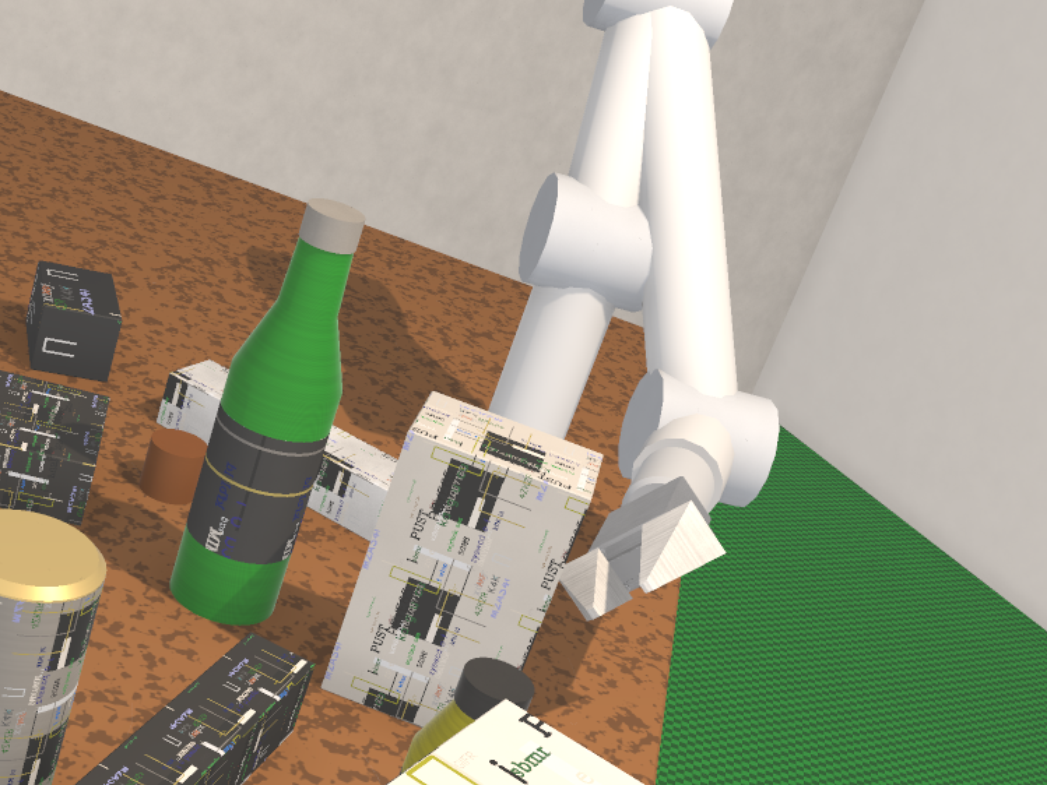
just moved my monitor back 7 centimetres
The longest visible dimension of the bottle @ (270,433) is 23 centimetres.
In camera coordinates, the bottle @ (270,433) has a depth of 83 centimetres.
